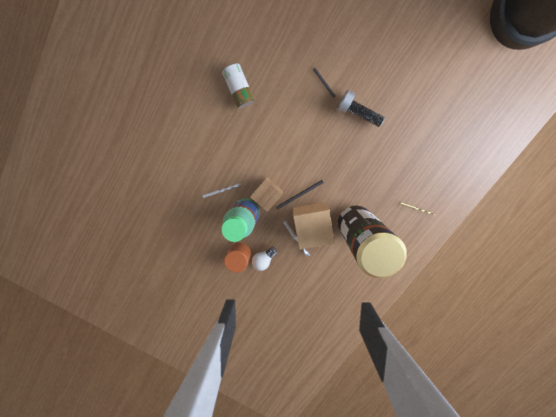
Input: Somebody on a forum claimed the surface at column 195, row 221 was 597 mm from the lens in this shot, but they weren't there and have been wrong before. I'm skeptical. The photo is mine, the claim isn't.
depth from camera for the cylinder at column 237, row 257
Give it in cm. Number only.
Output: 40.1
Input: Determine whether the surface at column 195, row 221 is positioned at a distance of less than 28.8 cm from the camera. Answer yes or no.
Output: no
